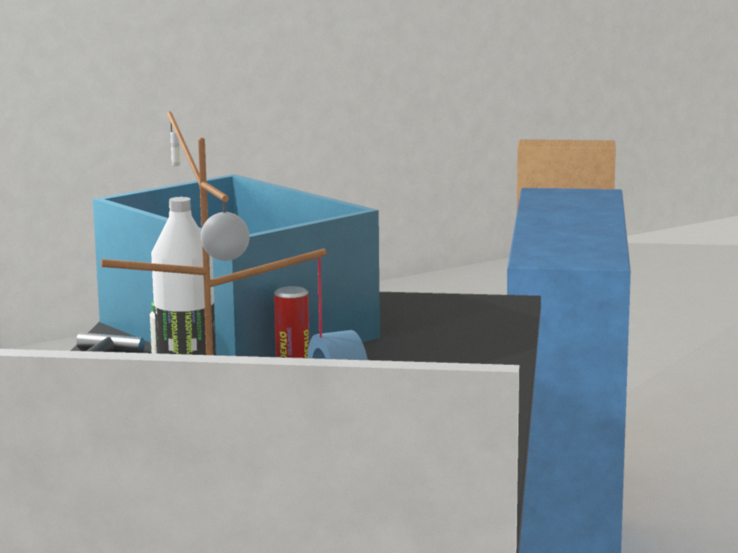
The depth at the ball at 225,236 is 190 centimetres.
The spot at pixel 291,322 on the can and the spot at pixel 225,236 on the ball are 66 centimetres apart.
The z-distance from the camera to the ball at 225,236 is 190 centimetres.
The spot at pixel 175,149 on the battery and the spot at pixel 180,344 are 36 centimetres apart.
